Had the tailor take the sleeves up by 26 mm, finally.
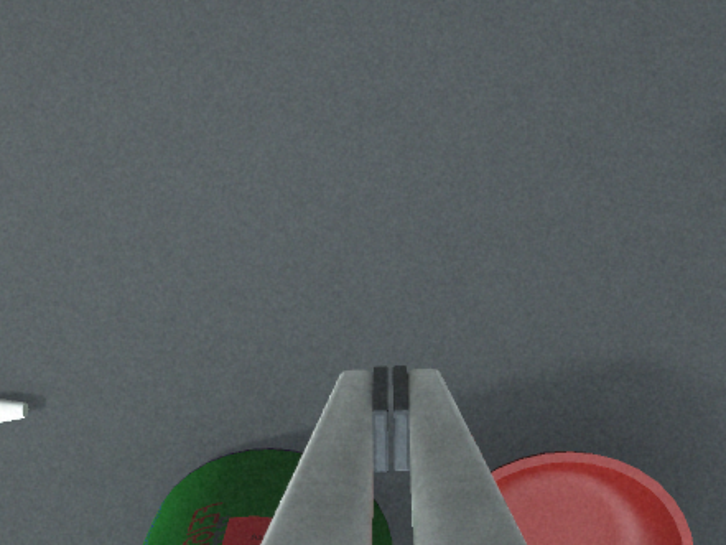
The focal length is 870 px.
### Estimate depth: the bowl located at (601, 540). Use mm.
268 mm

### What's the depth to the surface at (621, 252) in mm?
242 mm

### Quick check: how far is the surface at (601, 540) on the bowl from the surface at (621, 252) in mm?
92 mm

